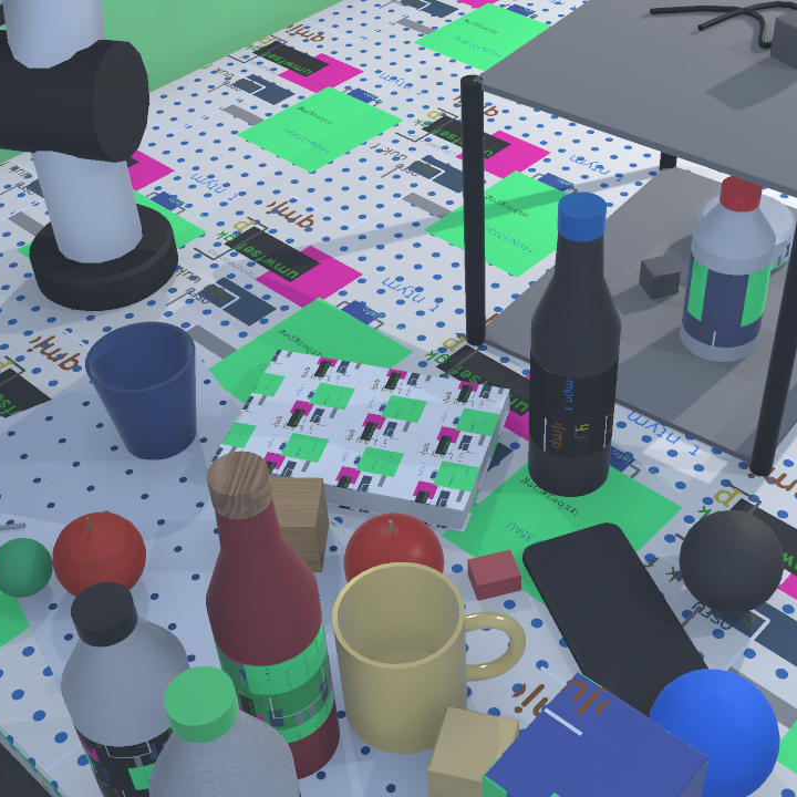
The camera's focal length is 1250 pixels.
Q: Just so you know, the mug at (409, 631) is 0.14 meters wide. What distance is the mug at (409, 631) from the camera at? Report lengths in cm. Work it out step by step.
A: Physical size ≈ 14.0 cm (your figure)
Endpoints: (345, 586), (466, 707)
Size in the image = sqrt((466 - 345)^2 + (707 - 586)^2) = 171 px
Distance from the camera = focal length * physical size / size in the image = 1250 * 14.0 / 171 = 102.3 cm
